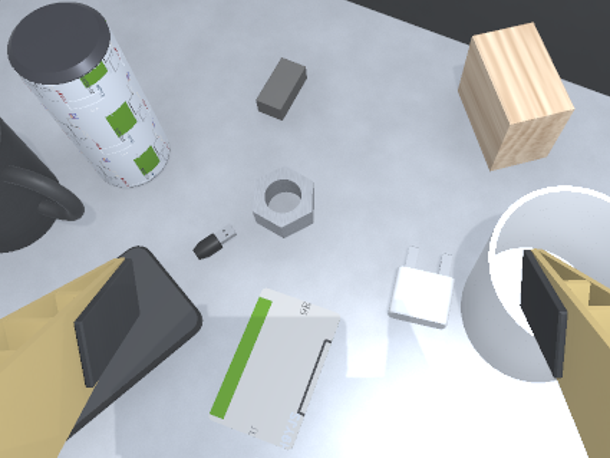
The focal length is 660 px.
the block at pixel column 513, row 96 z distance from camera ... 0.395 m
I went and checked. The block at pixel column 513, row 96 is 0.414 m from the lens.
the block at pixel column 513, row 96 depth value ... 0.414 m
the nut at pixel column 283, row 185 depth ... 0.467 m
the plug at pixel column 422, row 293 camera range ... 0.425 m
